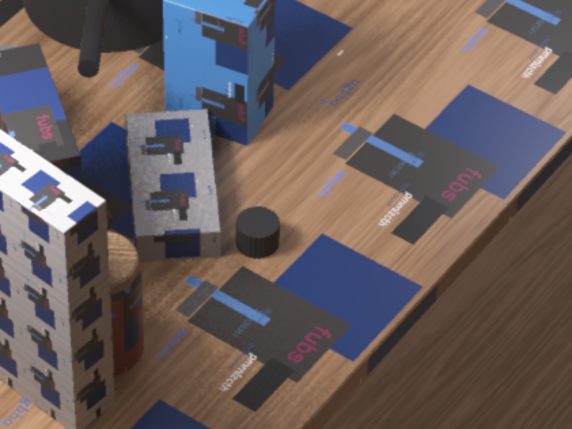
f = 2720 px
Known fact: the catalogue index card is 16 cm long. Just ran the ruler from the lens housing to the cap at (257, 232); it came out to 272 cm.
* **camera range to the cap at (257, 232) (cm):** 272
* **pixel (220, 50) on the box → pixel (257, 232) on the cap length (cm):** 19
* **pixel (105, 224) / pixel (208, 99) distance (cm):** 43
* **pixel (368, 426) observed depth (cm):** 353
